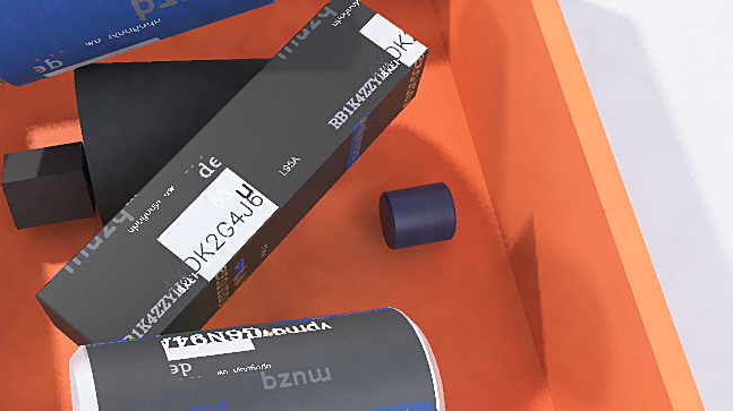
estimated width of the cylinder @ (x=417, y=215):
38 mm
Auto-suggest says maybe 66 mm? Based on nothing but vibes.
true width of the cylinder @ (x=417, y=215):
38 mm
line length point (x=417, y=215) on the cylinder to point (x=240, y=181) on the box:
123 mm
